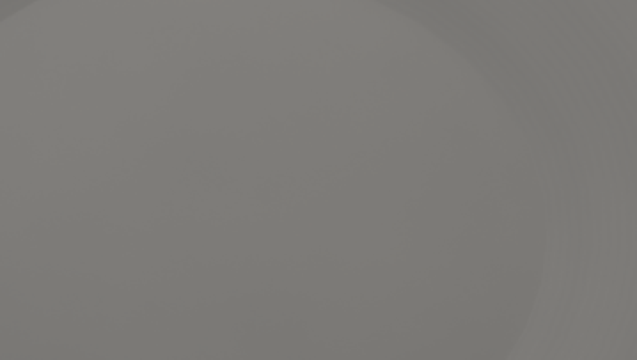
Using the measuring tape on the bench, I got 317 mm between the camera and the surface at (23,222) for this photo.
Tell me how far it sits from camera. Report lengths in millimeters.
317 mm.
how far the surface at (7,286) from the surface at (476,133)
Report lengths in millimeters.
144 mm.
